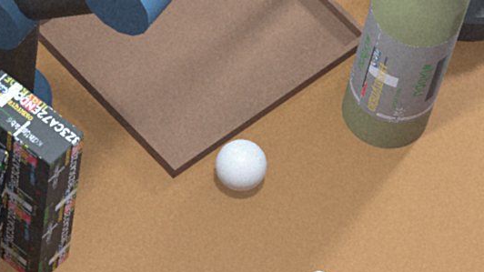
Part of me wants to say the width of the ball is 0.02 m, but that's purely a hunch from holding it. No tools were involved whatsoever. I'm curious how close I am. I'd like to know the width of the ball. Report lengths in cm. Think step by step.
Depth ≈ 202.8 cm
Opposite edges: (216, 165), (266, 165)
Apparent size = 266 - 216 = 50 px
Focal length ≈ 2440 px
Actual size = depth · apparent size / focal length = 202.8 · 50 / 2440 = 4.2 cm
